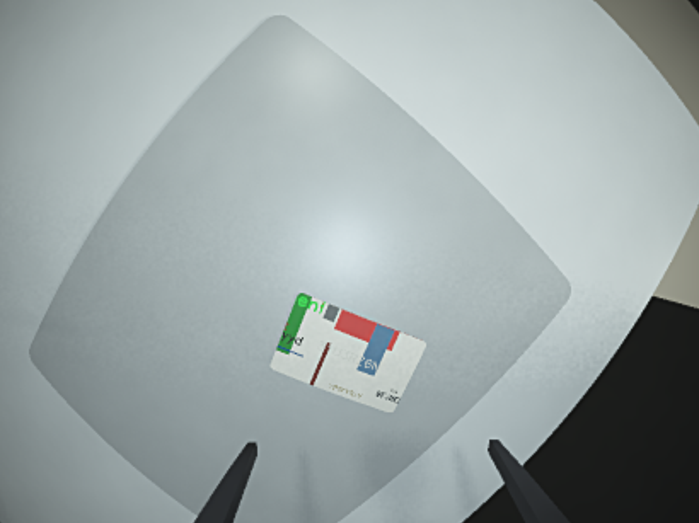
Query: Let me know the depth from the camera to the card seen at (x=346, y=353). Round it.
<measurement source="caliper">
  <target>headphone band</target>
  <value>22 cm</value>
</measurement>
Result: 23 cm
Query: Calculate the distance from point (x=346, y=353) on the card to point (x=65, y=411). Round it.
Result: 24 cm
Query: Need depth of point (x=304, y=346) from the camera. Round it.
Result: 23 cm
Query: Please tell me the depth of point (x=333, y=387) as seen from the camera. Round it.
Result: 23 cm
